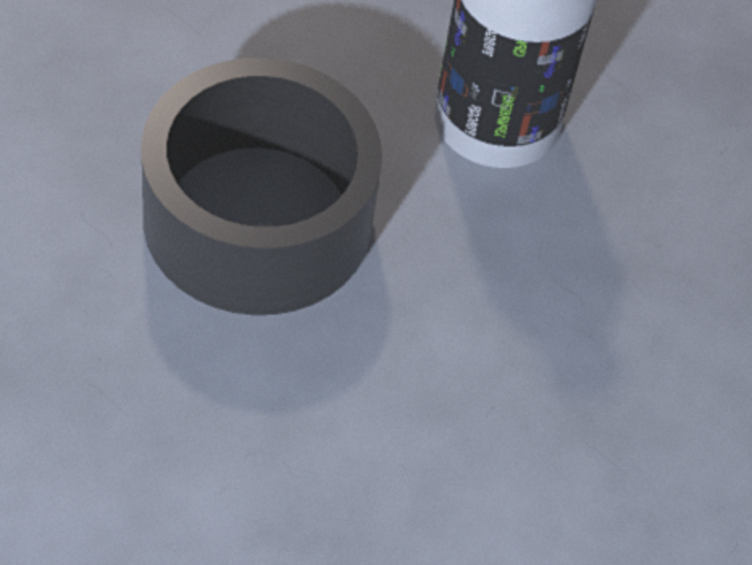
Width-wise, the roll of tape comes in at 0.092 m.
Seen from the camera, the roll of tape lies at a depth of 0.764 m.
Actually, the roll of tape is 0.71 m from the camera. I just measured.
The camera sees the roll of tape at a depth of 0.71 m.
